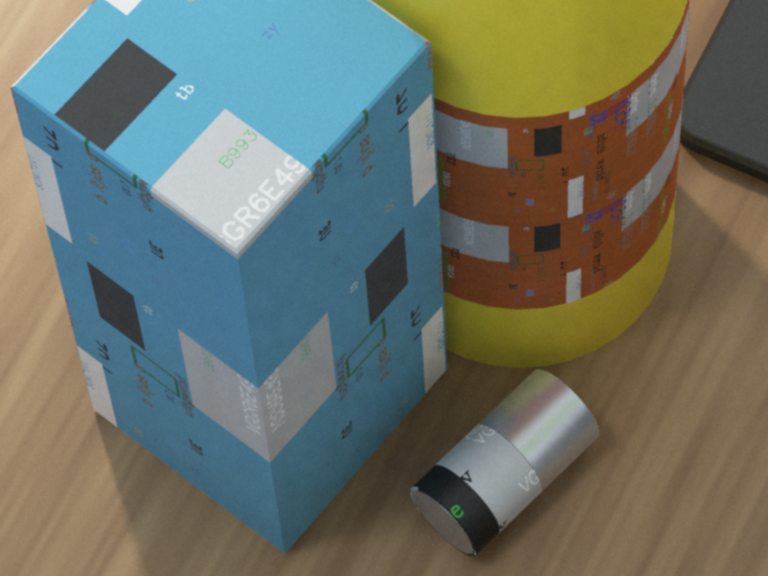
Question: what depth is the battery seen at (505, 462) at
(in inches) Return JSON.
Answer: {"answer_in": 42.7}

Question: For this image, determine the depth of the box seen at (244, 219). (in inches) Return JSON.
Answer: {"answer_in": 36.4}

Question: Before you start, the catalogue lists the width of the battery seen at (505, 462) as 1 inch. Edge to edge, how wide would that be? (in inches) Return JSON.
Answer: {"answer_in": 1}

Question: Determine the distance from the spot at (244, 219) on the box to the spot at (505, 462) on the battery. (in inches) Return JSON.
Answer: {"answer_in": 7.1}

